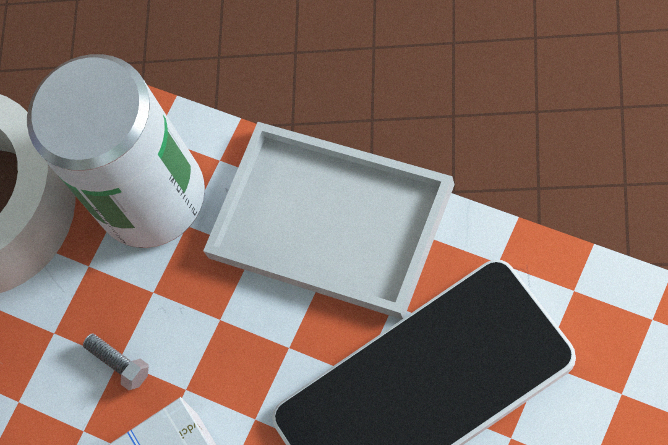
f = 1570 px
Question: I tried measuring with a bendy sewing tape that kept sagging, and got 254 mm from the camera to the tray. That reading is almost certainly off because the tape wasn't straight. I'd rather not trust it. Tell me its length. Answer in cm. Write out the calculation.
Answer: Depth: about 87.7 cm
Edges: (231, 186), (430, 249)
Size in pixels = sqrt((430 - 231)^2 + (249 - 186)^2) = 209 px
Physical size = depth * size in pixels / focal length = 87.7 * 209 / 1570 = 11.7 cm
